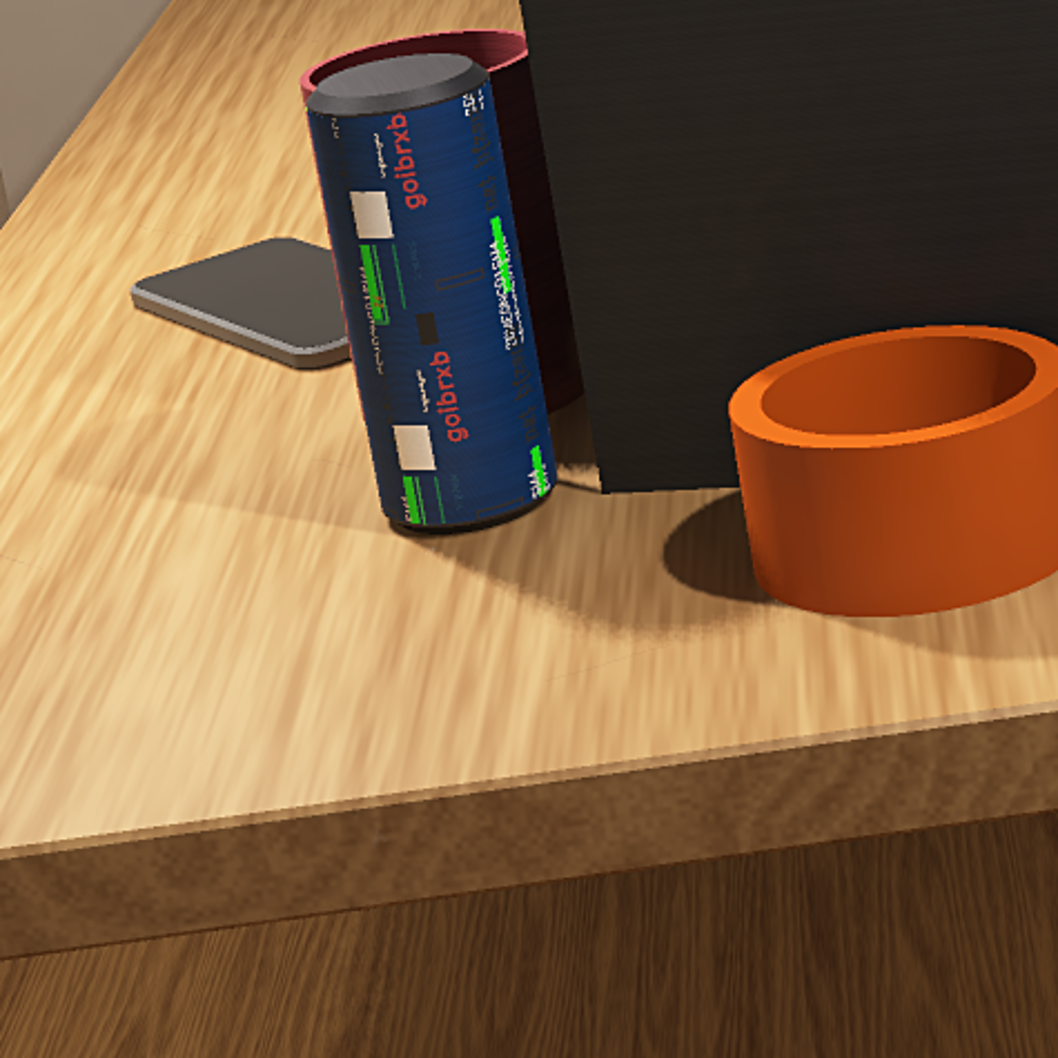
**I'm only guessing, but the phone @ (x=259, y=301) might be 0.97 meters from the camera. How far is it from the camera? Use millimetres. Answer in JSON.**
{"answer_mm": 1219}

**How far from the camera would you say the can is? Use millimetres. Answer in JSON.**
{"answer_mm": 969}

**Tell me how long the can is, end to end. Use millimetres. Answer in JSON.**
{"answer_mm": 139}

